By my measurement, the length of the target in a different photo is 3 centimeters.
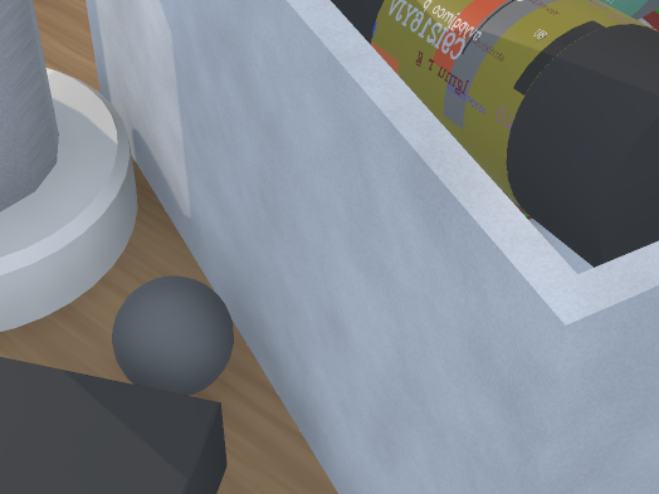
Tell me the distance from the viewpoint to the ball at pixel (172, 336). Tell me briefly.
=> About 40.6 centimeters.
